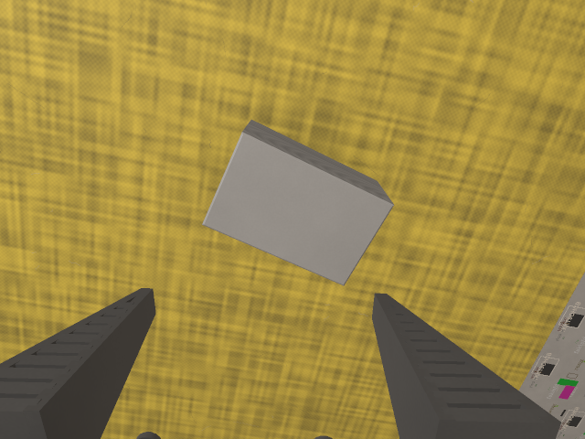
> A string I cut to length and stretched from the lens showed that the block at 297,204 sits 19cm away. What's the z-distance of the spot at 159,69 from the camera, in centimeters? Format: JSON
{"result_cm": 20.8}
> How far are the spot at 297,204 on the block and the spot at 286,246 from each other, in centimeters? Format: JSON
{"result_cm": 2.3}
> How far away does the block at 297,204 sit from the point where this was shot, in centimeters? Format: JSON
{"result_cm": 19}
